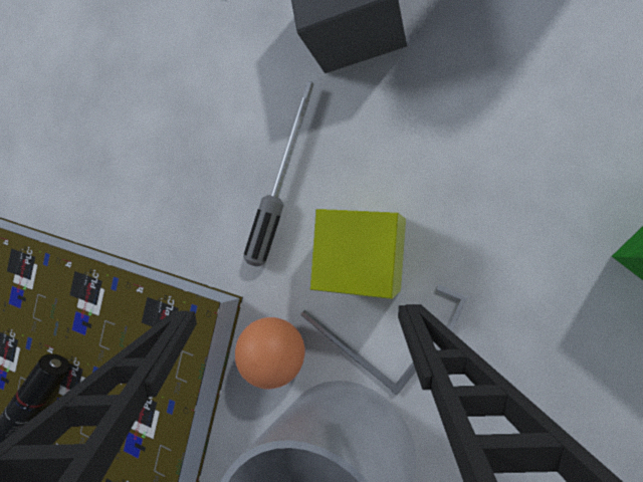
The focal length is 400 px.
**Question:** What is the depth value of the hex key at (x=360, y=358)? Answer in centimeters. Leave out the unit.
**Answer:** 23.2

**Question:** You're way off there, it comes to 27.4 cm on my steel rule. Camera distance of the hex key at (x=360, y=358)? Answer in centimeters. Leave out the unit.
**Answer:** 27.4

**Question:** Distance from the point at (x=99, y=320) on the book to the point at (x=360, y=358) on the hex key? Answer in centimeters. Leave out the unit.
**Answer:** 19.8

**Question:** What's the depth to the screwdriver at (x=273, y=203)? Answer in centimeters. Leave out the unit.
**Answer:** 28.3

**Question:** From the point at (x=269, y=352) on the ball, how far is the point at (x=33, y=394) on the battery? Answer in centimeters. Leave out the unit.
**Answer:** 19.1

